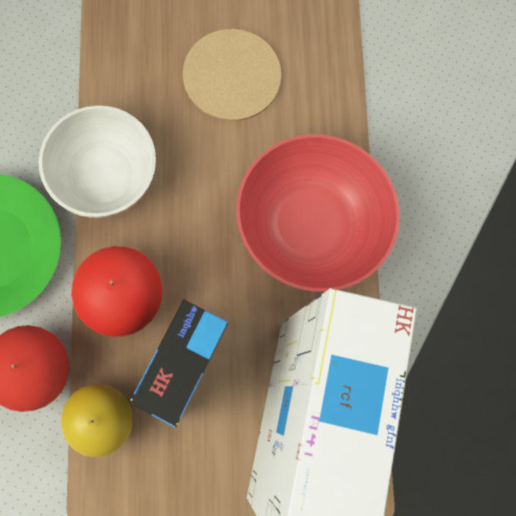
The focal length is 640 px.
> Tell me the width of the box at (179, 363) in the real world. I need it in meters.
0.036 m
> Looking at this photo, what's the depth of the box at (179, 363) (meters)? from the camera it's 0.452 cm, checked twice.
0.452 cm can't be right. It looks like about 0.452 m.
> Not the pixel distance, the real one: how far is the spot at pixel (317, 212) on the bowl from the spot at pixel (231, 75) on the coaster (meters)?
0.169 m
